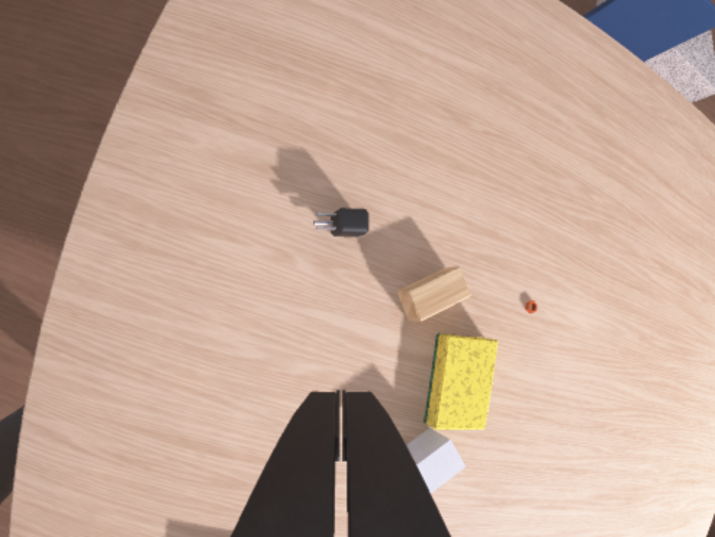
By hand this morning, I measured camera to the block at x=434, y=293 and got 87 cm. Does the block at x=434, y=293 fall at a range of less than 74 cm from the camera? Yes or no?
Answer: no
